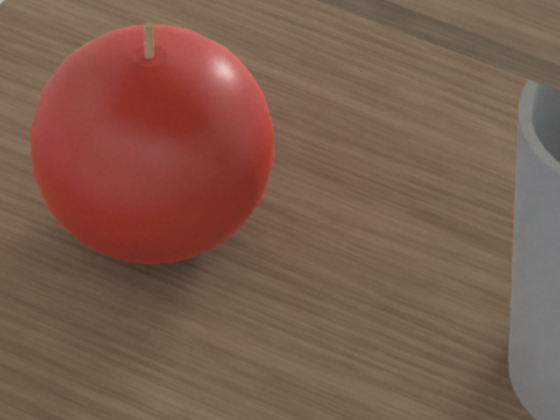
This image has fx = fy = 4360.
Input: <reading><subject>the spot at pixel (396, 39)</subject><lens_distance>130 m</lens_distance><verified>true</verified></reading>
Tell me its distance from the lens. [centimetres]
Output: 130 m can't be right. It looks like about 125.5 centimetres.
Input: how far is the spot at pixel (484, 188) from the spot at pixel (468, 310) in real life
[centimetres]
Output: 5.1 centimetres
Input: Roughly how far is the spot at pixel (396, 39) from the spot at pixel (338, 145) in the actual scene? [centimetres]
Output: 5.2 centimetres
